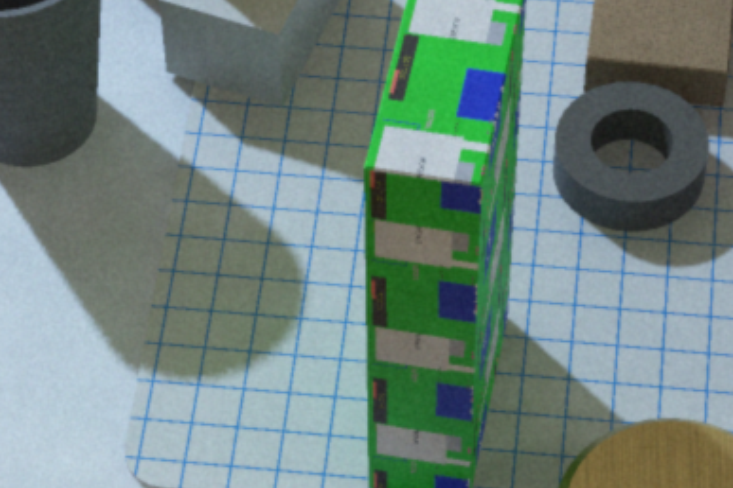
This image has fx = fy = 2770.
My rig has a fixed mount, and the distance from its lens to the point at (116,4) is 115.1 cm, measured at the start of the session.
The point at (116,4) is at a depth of 115.1 cm.
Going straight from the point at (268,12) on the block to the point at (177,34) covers 4.2 cm.
